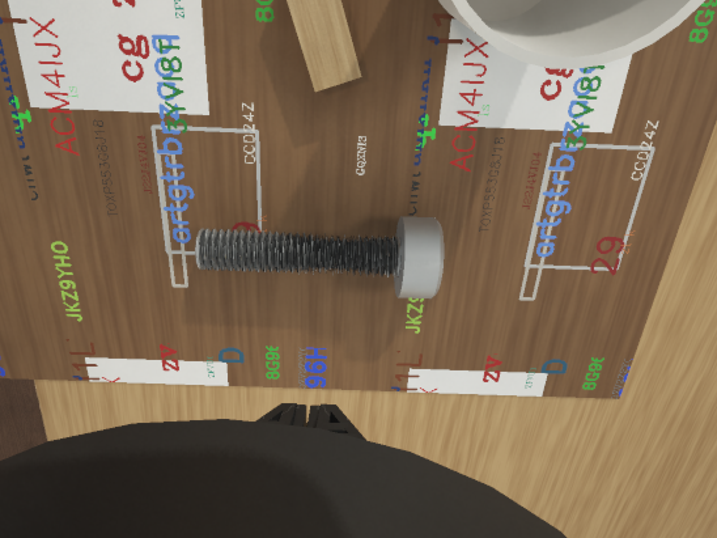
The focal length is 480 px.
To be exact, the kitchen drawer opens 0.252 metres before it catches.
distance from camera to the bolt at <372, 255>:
0.22 metres.
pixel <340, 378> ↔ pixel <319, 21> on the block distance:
0.184 metres.
